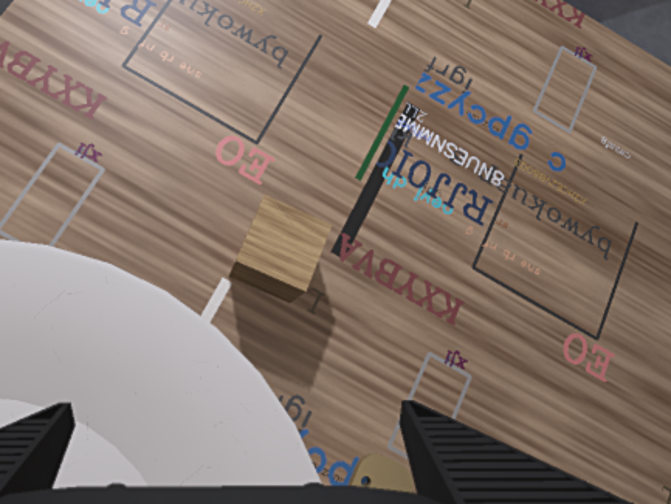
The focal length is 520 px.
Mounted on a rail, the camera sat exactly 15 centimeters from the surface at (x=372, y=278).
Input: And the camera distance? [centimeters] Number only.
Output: 15
